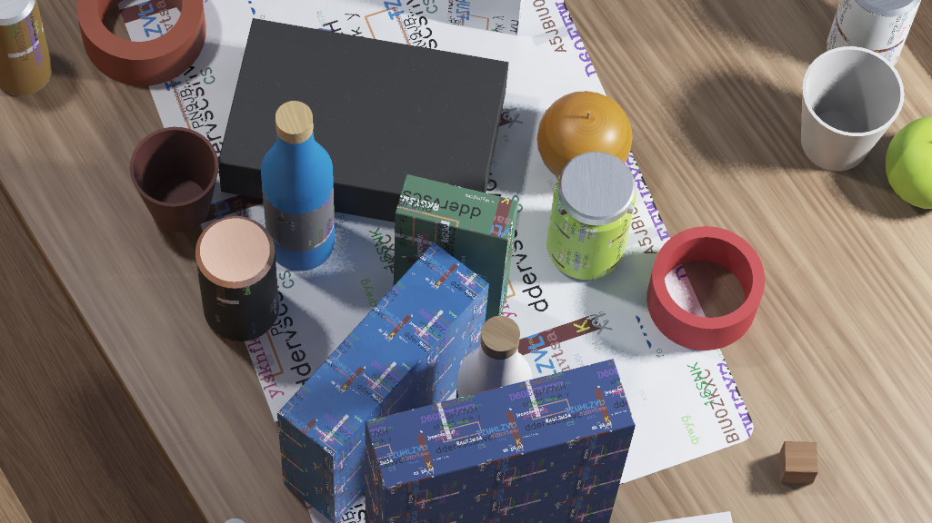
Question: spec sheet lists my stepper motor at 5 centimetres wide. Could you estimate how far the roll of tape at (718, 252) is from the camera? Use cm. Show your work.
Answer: Actual span ≈ 9.5 cm
Edge pixels: (651, 274), (759, 301)
Apparent span = √((759 - 651)² + (301 - 274)²) = 111 px
Focal length ≈ 2580 px
Depth = focal length × actual span / apparent span = 2580 × 9.5 / 111 = 220.8 cm
